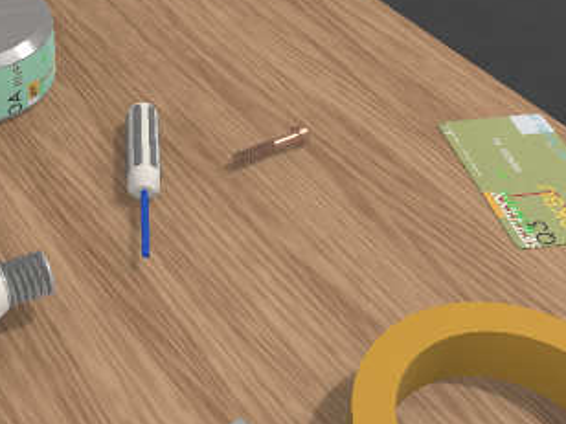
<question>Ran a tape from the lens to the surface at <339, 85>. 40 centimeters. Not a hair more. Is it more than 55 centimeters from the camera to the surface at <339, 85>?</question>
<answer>No.</answer>
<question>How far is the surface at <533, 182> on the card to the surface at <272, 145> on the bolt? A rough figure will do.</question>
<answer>10 centimeters.</answer>
